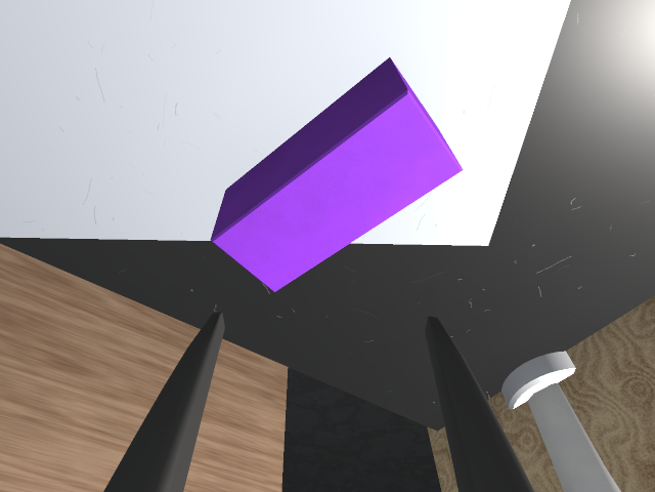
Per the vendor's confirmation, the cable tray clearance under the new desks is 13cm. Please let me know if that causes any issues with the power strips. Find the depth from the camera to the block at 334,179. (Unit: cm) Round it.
I'd estimate 20cm.
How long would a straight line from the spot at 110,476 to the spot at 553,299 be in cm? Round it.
About 53cm, straight-line.
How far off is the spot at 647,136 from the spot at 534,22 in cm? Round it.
Around 10cm.
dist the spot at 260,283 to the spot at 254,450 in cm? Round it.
Approximately 46cm.
